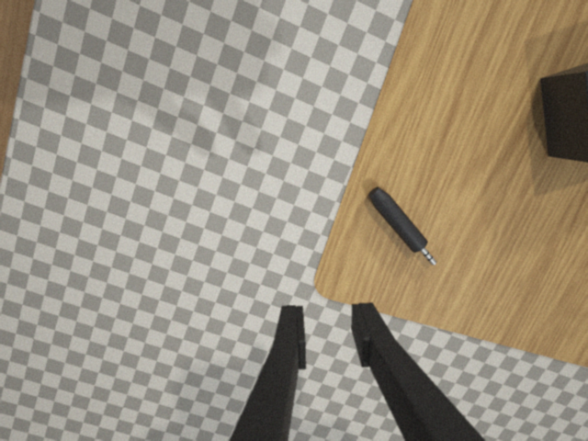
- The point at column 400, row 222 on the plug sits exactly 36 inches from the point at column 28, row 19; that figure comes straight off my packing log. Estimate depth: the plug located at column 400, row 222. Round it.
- 7 inches
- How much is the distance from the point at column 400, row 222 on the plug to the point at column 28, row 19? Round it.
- 36 inches
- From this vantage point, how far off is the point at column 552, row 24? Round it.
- 7 inches
